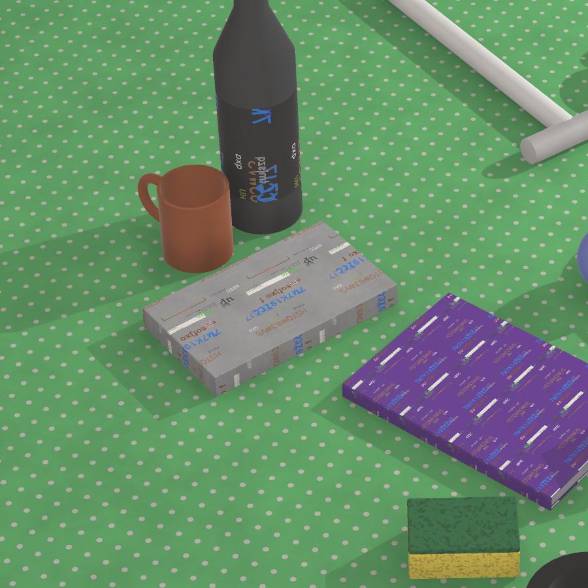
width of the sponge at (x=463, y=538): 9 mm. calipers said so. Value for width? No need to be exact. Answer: About 9 centimetres, going by the photo. Is 9 mm a typo?
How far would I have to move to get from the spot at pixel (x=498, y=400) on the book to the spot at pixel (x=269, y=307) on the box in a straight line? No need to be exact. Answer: 24 centimetres.
